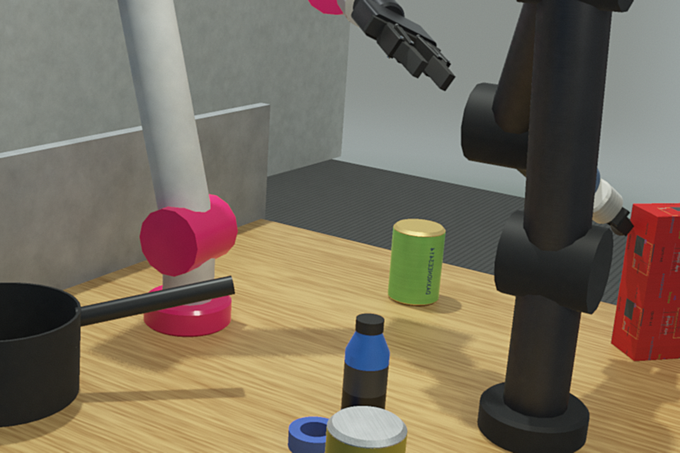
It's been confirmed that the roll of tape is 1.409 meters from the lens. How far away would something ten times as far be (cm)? 1409 cm
